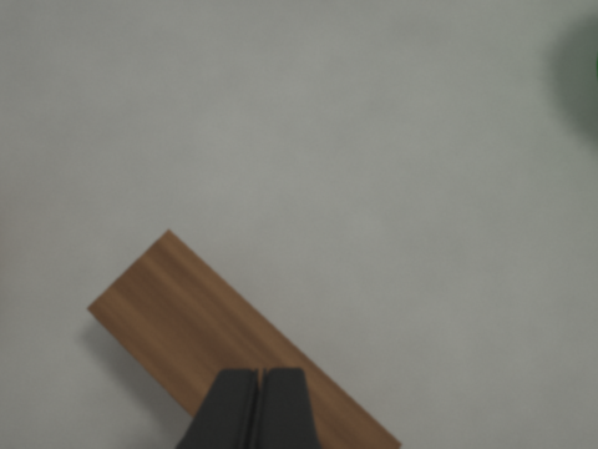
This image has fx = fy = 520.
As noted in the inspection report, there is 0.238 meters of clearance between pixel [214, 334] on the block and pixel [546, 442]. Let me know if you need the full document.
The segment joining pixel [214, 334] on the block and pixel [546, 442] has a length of 0.238 meters.
